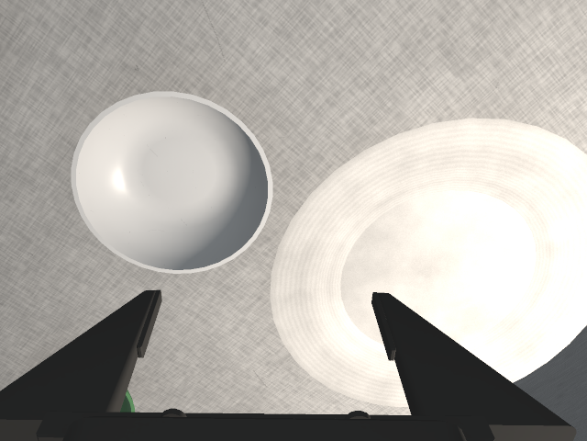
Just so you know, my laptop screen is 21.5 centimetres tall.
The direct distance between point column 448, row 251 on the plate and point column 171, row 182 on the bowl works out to 21.3 centimetres.
